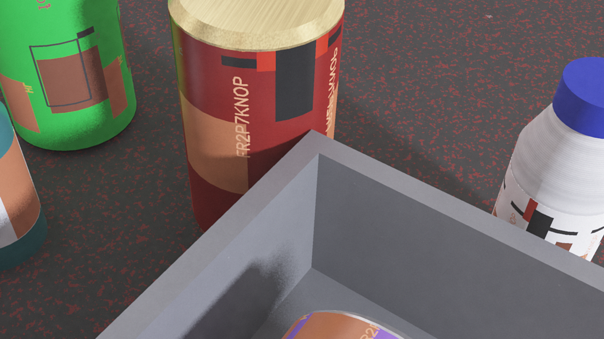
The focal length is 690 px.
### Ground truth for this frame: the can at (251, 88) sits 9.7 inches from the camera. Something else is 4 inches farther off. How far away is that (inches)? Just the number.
13.7

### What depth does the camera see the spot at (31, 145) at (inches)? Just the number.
14.5

